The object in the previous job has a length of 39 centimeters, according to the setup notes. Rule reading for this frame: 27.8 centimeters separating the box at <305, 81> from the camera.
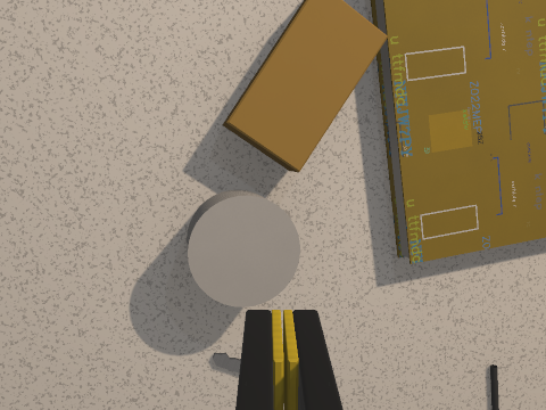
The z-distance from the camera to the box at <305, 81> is 27.8 centimeters.
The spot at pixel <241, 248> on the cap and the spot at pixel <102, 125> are 11.6 centimeters apart.
